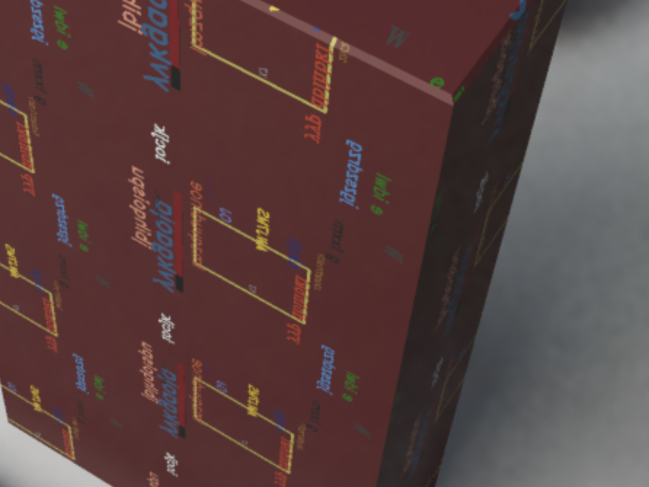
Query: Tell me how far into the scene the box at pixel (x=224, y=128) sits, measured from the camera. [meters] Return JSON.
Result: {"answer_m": 0.238}
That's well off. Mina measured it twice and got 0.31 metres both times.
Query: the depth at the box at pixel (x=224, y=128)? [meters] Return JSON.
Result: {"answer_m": 0.31}
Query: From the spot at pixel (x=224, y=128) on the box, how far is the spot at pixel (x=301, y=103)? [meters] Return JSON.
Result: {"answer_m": 0.024}
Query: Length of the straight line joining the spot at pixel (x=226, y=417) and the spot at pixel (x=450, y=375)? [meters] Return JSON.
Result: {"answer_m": 0.055}
